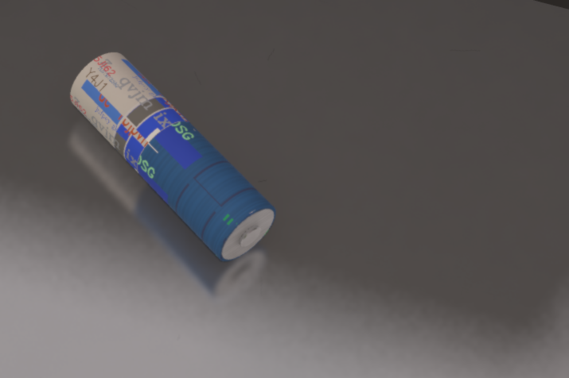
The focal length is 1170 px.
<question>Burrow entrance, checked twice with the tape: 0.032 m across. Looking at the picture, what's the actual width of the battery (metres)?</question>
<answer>about 0.02 m</answer>
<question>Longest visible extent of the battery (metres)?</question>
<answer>about 0.073 m</answer>
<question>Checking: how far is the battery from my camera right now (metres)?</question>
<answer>about 0.326 m</answer>
